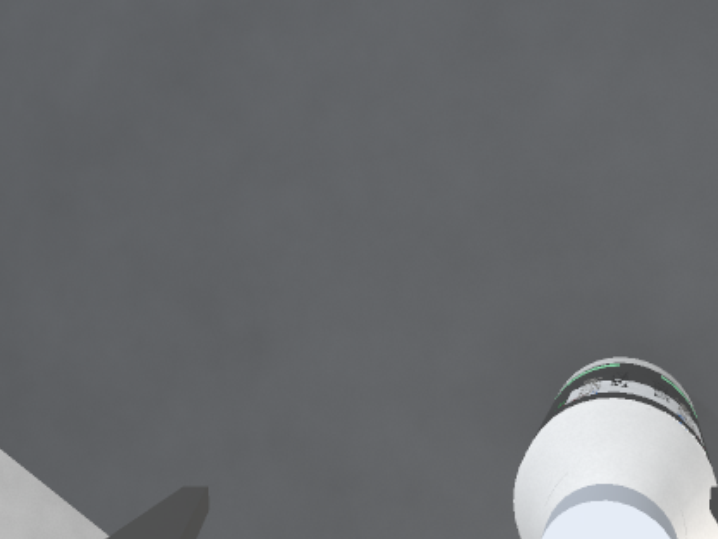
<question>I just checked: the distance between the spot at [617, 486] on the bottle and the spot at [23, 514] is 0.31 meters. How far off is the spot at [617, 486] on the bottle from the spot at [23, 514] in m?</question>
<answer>0.31</answer>
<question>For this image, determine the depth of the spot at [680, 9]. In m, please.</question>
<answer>0.3</answer>
